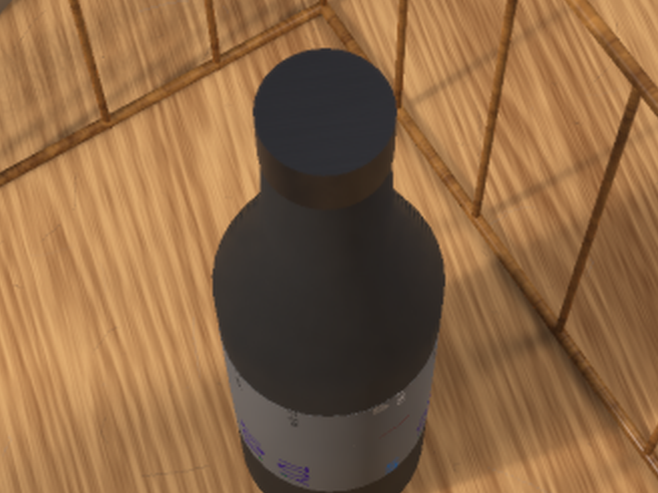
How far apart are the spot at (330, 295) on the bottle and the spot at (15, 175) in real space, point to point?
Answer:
Somewhere around 22.9 centimetres.
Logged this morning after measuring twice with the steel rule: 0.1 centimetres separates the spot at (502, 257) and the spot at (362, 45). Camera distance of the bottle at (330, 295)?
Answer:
Its depth is about 40.4 centimetres.
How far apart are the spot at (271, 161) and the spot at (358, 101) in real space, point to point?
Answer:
About 2.2 centimetres, straight-line.
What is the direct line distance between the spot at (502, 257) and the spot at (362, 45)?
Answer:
Roughly 9.9 centimetres. The 0.1 centimetres figure must have the wrong number or unit.
